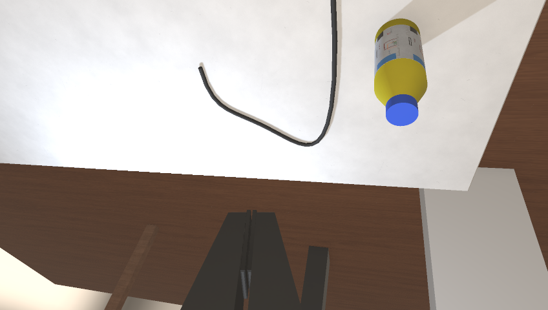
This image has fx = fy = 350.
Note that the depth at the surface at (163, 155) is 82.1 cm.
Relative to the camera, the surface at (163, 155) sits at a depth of 82.1 cm.
